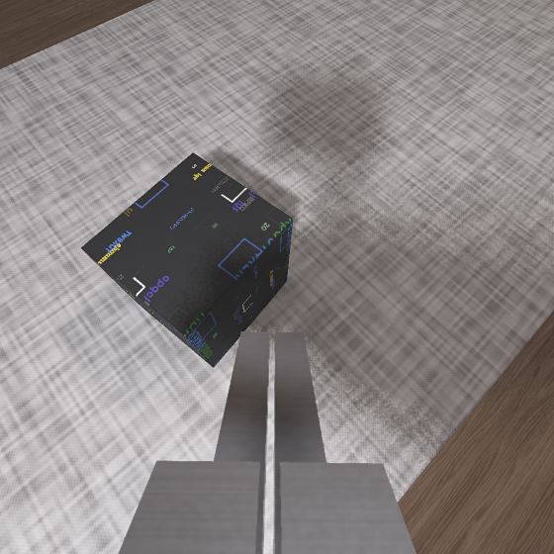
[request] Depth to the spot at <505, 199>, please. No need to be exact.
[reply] It's roughly 13 in from the lens.
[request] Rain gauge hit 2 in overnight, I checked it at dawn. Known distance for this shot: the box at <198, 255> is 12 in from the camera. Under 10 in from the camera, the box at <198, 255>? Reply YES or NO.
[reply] NO
